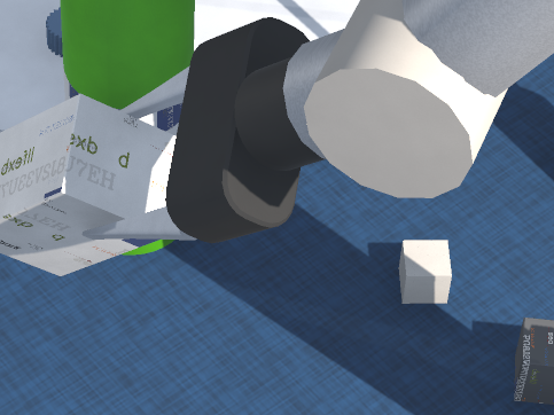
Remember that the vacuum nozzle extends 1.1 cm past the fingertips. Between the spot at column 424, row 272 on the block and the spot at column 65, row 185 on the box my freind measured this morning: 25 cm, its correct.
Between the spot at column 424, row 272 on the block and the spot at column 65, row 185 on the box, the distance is 25 cm.
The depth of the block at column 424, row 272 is 118.3 cm.
